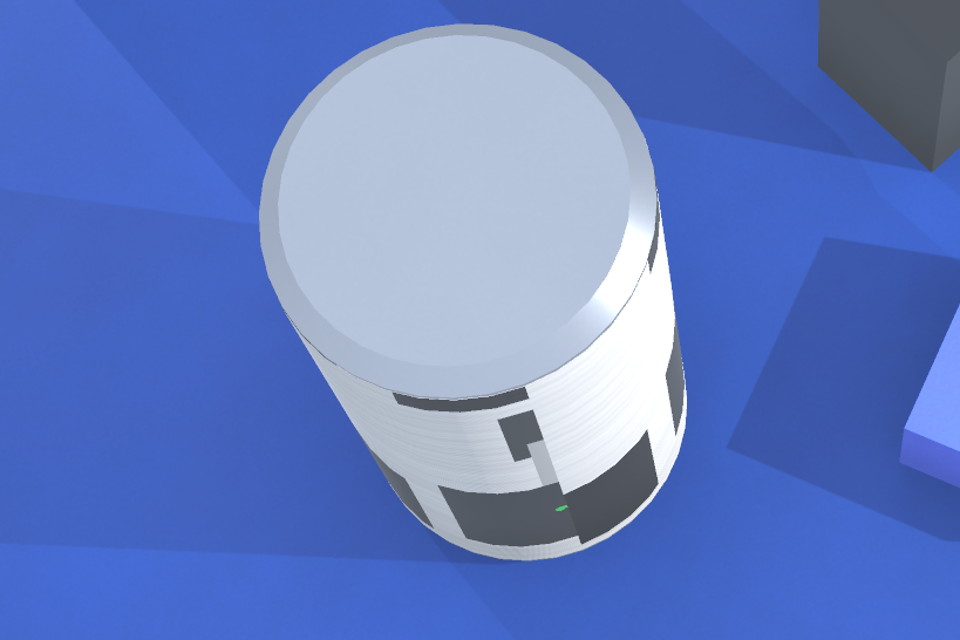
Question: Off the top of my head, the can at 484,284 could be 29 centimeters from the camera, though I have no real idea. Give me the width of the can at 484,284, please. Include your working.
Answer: Depth ≈ 40.6 cm
Edge pixels: (290, 321), (667, 267)
Span in the image = √((667 - 290)² + (321 - 267)²) = 381 px
Focal length ≈ 2440 px
Physical span = depth · span in the image / focal length = 40.6 · 381 / 2440 = 6.3 cm
